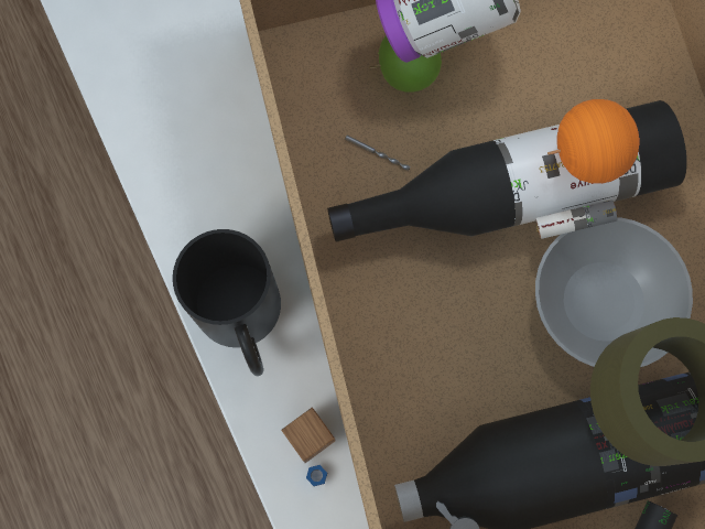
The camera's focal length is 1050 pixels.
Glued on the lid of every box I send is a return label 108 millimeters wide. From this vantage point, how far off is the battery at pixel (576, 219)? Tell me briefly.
Roughly 875 millimeters from the viewpoint.

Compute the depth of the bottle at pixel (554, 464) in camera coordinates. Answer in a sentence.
I'd estimate 800 millimeters.

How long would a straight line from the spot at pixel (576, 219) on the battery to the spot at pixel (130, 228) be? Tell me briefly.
1076 millimeters or so.

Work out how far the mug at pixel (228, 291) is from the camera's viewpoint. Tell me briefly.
About 923 millimeters from the camera.

